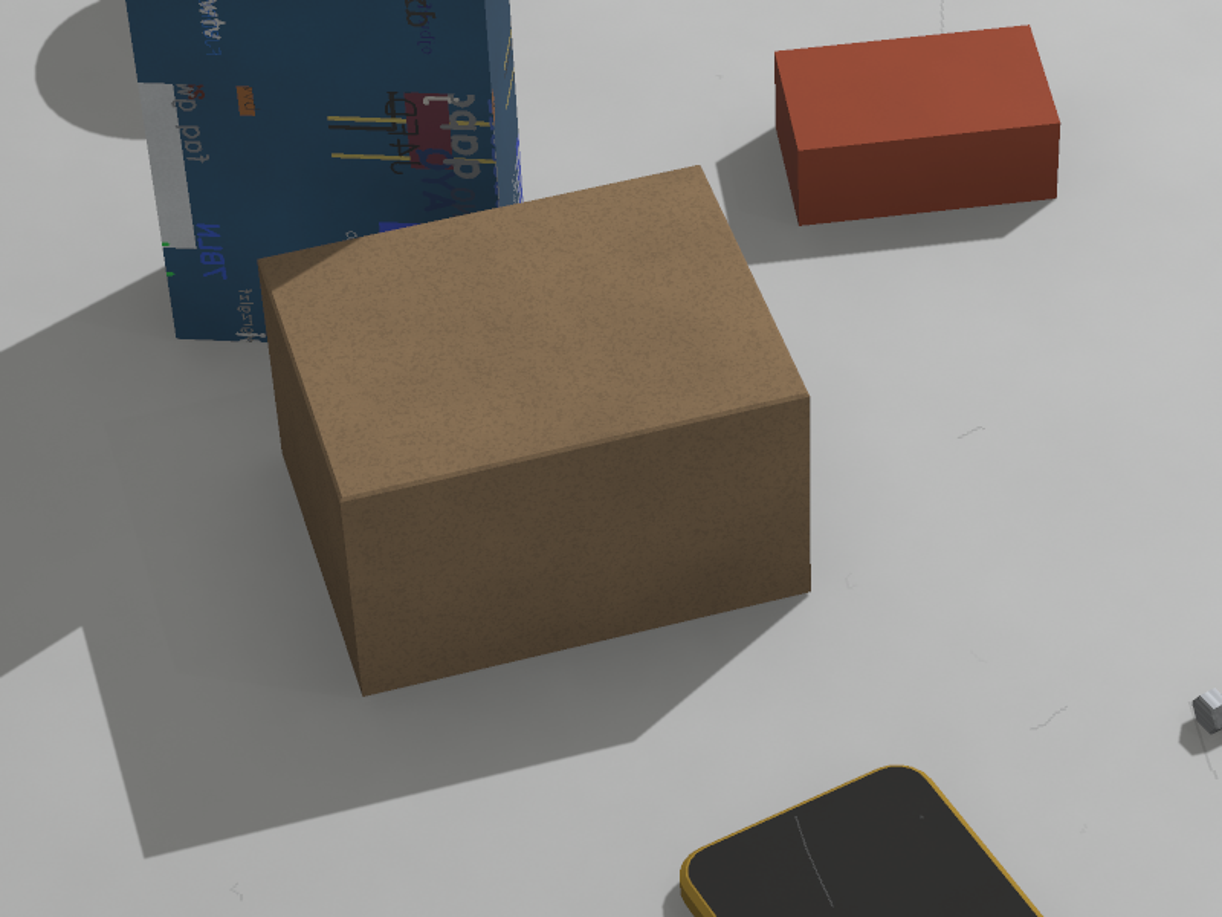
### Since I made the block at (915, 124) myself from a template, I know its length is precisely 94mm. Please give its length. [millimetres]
94mm

